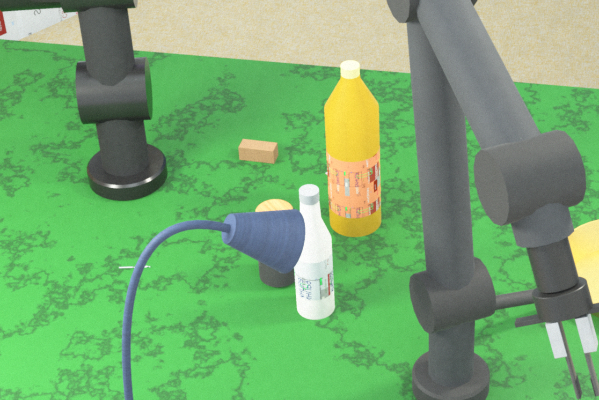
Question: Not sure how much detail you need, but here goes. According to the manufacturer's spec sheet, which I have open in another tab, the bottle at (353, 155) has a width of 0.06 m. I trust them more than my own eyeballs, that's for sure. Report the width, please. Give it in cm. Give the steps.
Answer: True size: about 6.0 cm (your figure)
There's nothing to calculate: the width is 6.0 cm.
